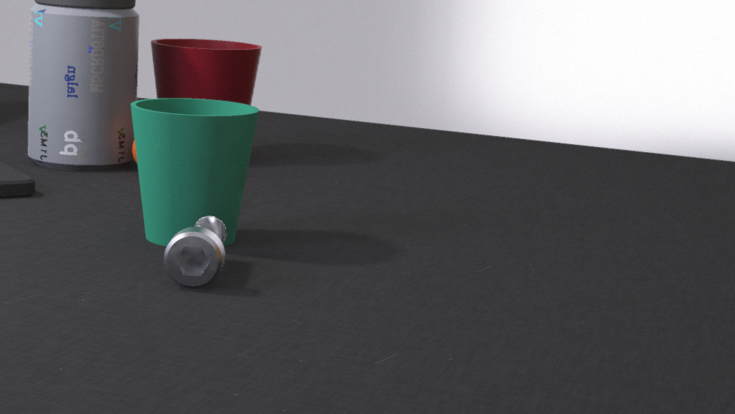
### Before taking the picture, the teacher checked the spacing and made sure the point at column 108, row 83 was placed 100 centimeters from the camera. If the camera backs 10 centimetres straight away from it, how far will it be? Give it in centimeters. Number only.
110

